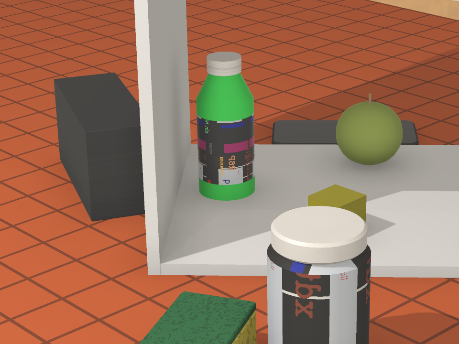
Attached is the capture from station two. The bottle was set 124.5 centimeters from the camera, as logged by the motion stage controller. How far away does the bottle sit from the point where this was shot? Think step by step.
Depth = 124.5 cm (as stated)
No estimate is needed, so the answer is 124.5 cm.
